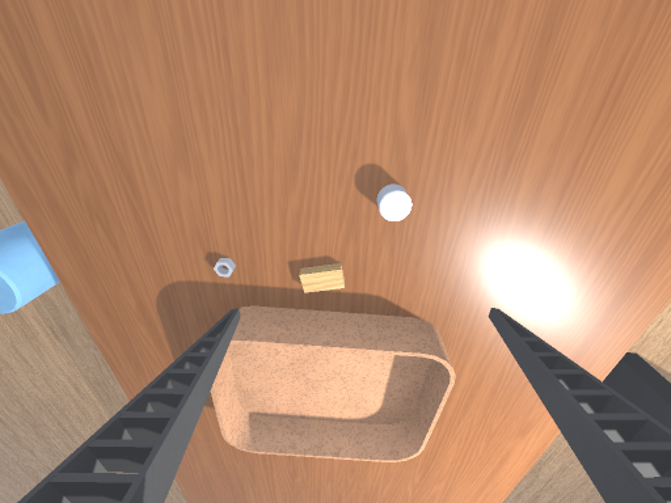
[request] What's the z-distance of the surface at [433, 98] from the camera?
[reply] Depth: 22.7 centimetres.
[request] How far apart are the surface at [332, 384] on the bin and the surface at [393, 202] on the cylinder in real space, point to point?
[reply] The distance is about 30.5 centimetres.
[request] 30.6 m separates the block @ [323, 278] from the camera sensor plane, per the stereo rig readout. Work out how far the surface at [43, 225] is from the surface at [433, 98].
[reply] I'd say 41.9 centimetres.
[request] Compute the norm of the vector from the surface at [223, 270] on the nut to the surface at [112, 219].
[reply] The distance is about 12.6 centimetres.
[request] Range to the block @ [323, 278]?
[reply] It looks closer to 30.6 centimetres, so I'd double-check that 30.6 m.
